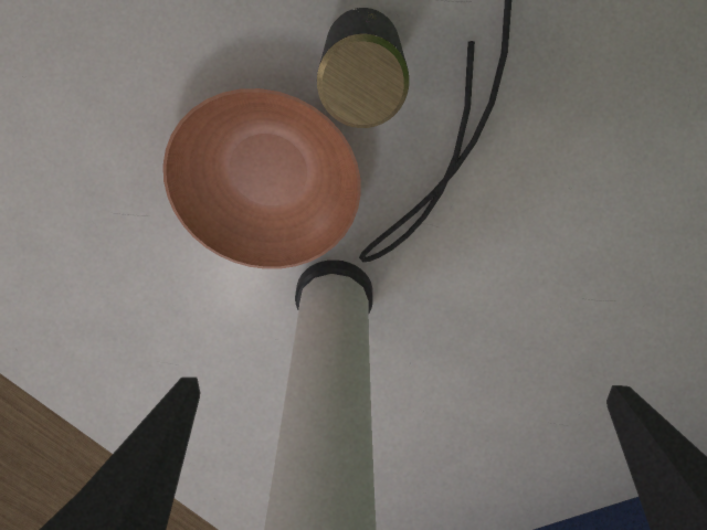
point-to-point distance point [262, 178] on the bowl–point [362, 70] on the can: 20.7 cm
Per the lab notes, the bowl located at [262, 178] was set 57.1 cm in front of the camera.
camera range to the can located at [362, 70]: 39 cm
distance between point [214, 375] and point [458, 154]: 44.2 cm
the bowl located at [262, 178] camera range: 57.1 cm
